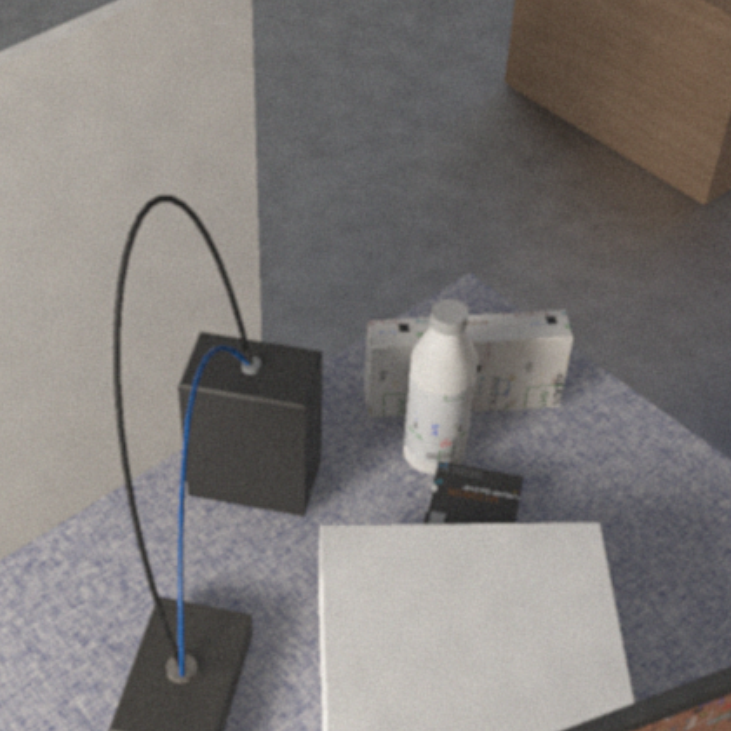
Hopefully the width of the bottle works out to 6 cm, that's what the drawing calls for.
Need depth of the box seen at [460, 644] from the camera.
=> 105 cm
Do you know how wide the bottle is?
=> 5 cm
